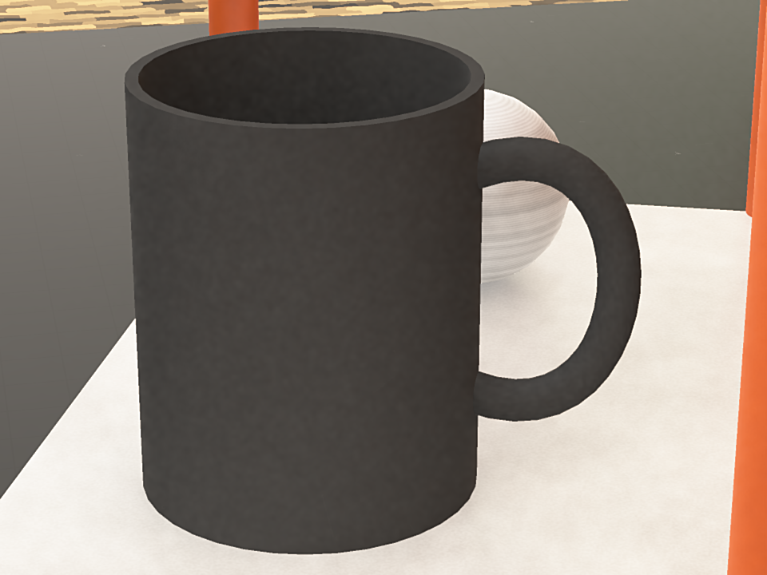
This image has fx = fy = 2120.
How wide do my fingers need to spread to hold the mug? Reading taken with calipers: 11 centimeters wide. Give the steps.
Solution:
Real size = 11.0 cm (given)
There's nothing to calculate: the width is 11.0 cm.
